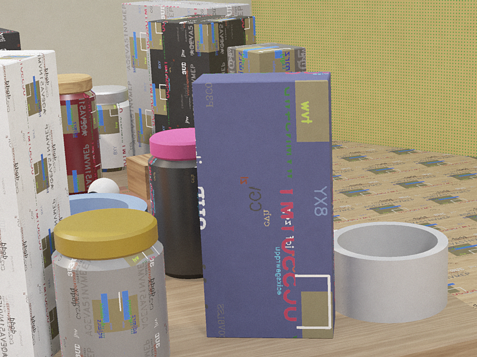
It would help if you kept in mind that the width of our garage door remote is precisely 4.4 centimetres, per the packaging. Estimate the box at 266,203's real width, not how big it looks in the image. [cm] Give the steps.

Depth ~ 63.4 cm
Edge pixels: (199, 207), (333, 204)
Apparent size = sqrt((333 - 199)**2 + (207 - 204)**2) = 134 px
Focal length ~ 940 px
Actual size = depth * apparent size / focal length = 63.4 * 134 / 940 = 9.0 cm
